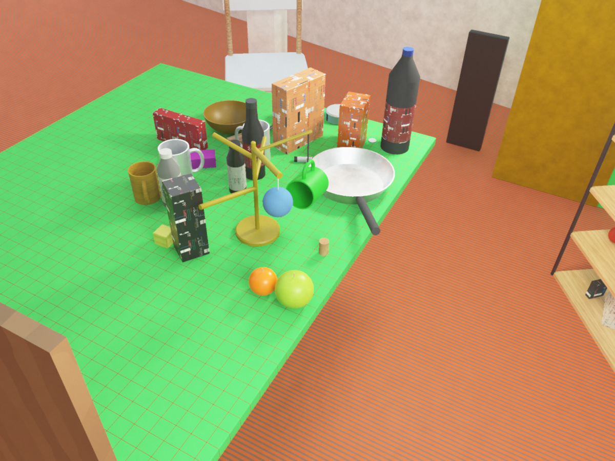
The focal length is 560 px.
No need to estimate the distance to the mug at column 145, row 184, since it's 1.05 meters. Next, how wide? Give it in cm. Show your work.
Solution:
Distance = 105.0 cm, as given
Opposite edges: (131, 185), (158, 180)
Apparent size = sqrt((158 - 131)^2 + (185 - 180)^2) = 27 px
Real size = distance * apparent size / focal length = 105.0 * 27 / 560 = 5.1 cm
